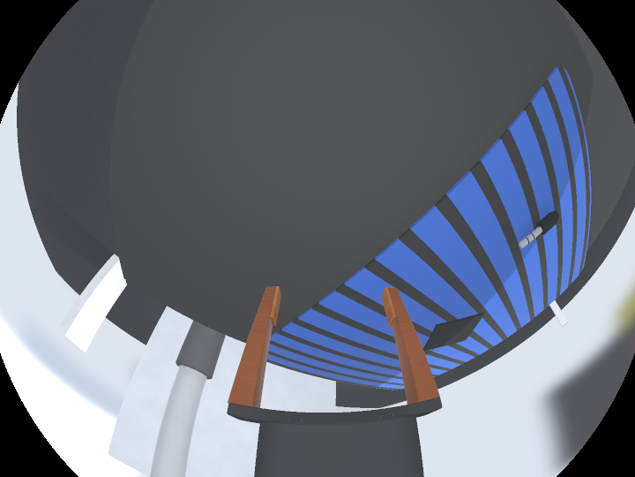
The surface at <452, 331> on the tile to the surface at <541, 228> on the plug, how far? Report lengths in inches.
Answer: approx. 6.4 in
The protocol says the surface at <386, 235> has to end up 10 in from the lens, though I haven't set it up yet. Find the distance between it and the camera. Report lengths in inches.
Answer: approx. 5.4 in
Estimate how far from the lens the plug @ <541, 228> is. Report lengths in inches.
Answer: approx. 4.3 in
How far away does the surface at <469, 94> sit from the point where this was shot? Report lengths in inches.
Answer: approx. 3.1 in
